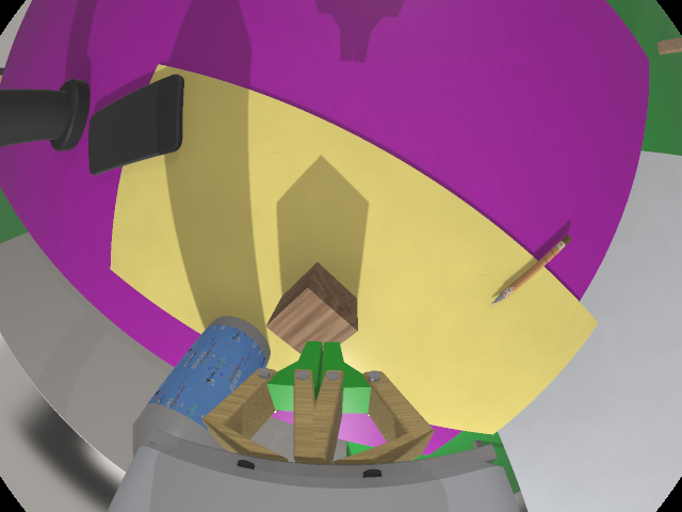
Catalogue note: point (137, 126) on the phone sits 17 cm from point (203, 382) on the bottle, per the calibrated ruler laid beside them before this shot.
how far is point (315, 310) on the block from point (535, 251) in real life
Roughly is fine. It comes to 15 cm.
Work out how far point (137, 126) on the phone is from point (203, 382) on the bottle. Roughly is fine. Straight line: 17 cm.
